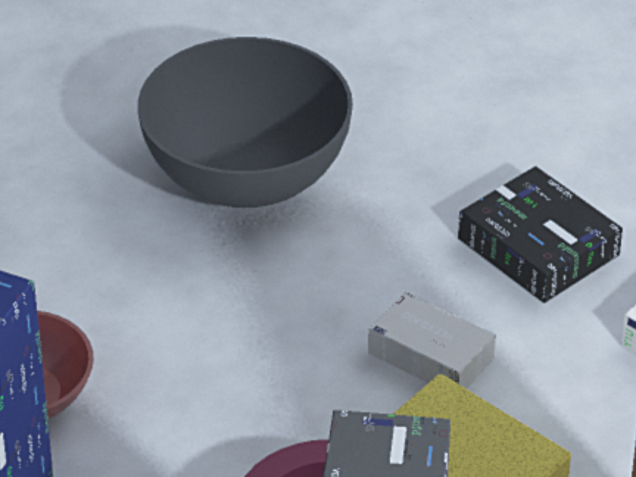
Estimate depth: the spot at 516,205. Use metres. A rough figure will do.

approximately 1.7 metres

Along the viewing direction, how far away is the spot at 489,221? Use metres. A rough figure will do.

approximately 1.7 metres

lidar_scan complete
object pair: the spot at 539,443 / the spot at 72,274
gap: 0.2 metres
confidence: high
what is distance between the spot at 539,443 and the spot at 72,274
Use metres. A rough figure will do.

0.2 metres

